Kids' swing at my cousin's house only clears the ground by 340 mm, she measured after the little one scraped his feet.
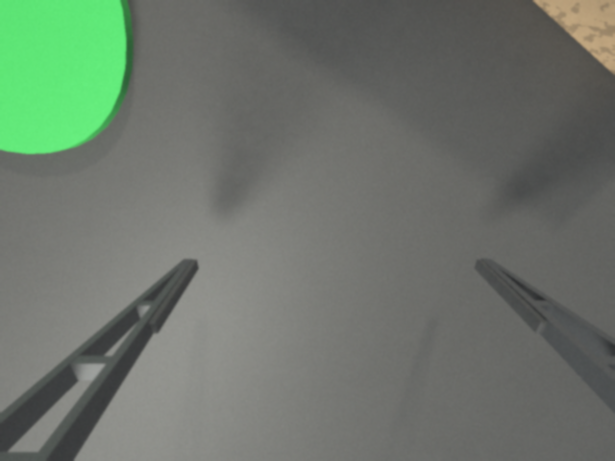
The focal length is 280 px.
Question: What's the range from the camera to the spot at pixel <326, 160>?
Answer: 103 mm

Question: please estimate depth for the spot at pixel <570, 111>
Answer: 96 mm

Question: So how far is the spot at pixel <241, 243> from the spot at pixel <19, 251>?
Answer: 96 mm

